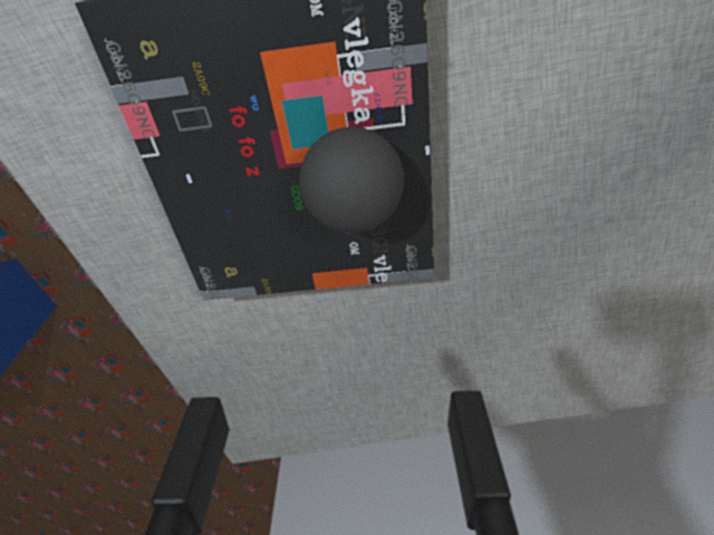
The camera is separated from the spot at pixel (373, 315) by 38.9 cm.
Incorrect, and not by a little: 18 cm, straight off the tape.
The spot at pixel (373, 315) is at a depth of 18 cm.
